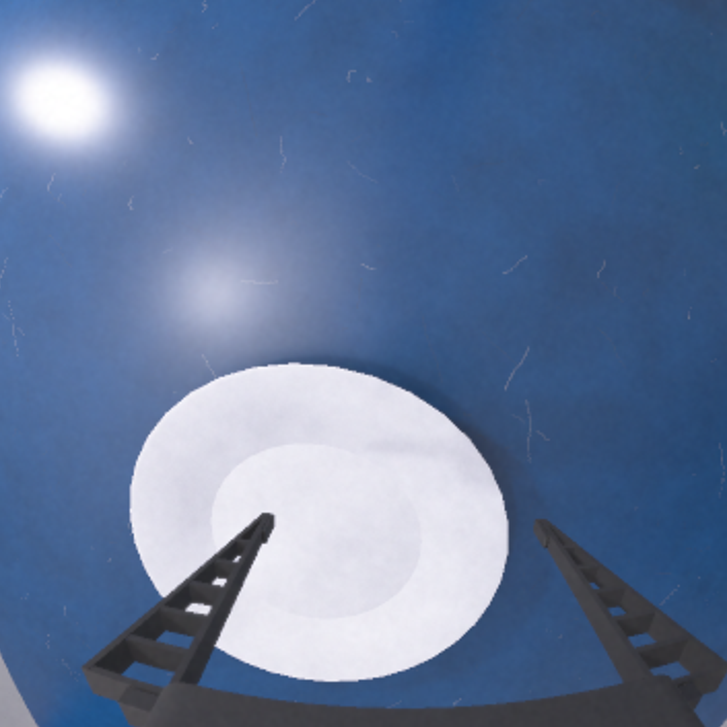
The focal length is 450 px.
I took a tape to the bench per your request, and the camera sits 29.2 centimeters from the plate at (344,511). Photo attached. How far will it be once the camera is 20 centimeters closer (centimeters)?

9.2

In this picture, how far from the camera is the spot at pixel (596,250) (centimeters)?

25.6

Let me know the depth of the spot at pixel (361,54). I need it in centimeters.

23.9

